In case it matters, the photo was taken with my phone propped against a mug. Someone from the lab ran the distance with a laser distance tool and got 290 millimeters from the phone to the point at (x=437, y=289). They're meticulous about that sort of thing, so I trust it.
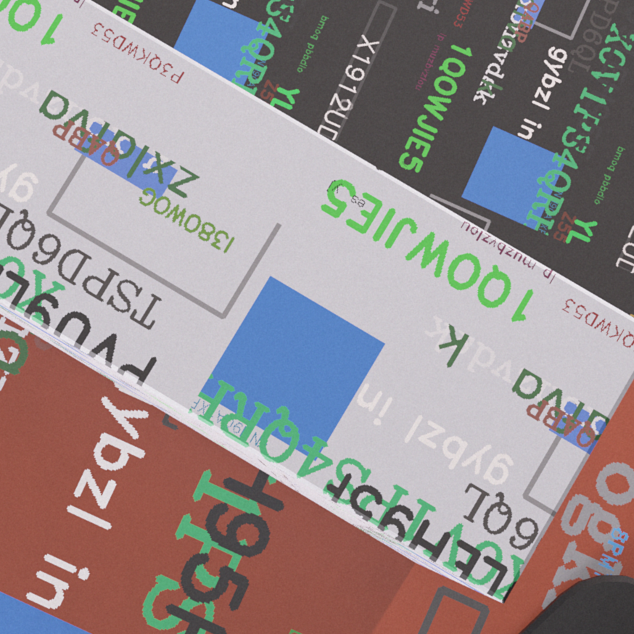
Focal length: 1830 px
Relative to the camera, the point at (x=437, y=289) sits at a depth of 290 millimeters.
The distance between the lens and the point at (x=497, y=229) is 1182 millimeters.
